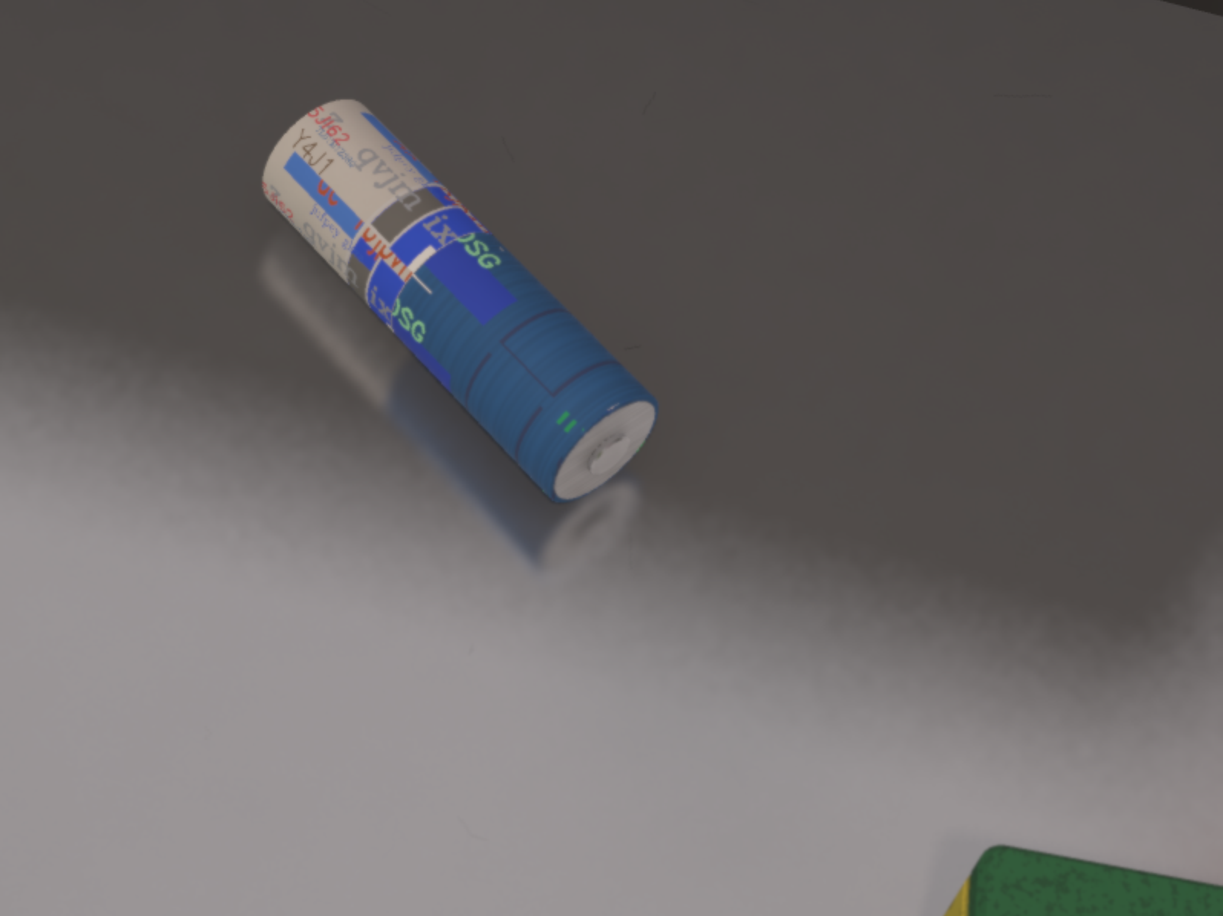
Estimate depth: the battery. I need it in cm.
32.6

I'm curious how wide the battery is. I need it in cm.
2

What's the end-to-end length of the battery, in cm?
7.3

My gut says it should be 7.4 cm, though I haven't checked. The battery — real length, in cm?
7.3

